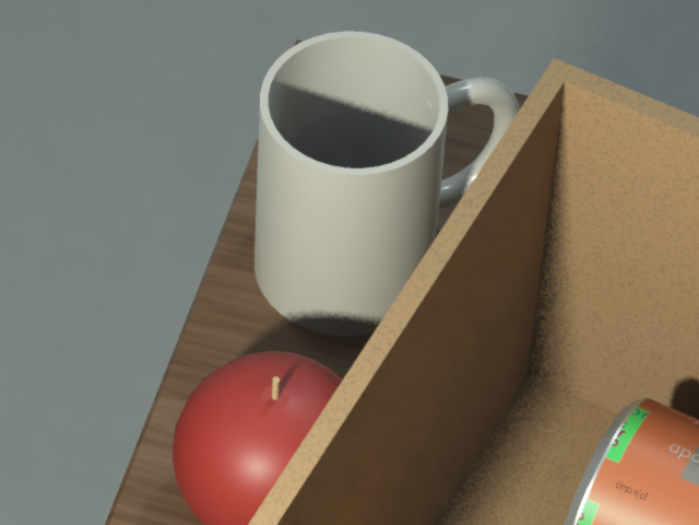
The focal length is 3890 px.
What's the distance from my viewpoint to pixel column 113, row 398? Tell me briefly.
Pixel column 113, row 398 sits about 2.5 m away.
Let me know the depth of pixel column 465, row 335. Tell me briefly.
Depth: 1.34 m.
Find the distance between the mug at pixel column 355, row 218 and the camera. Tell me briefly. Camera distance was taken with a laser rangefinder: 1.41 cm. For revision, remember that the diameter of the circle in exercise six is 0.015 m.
I think there's been a mix-up: it looks like 1.41 m, not 1.41 cm.
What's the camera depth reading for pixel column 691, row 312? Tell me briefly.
Its depth is about 1.38 m.
